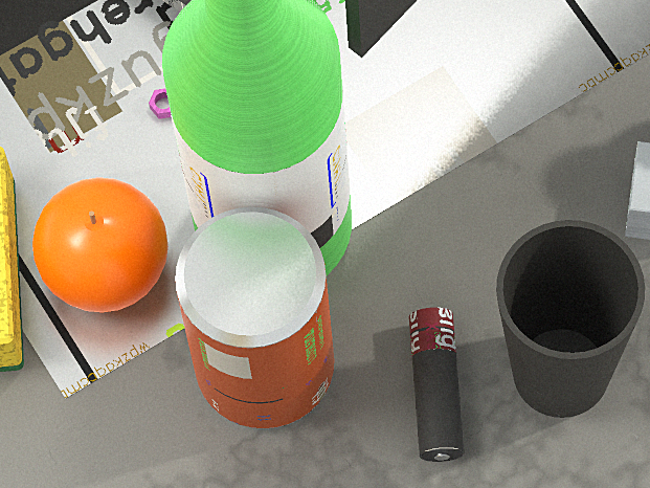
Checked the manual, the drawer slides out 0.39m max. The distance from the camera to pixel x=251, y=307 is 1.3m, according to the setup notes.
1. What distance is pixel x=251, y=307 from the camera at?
The depth is 1.3m.
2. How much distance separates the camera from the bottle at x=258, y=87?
The depth is 1.24m.
